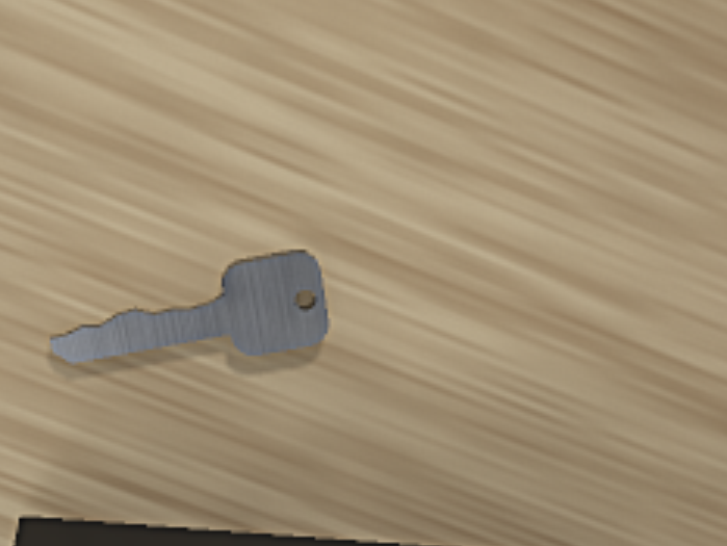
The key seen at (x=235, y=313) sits 23.4 centimetres from the camera.
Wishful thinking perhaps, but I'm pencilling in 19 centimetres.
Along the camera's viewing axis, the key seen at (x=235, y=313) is 23.4 centimetres out.
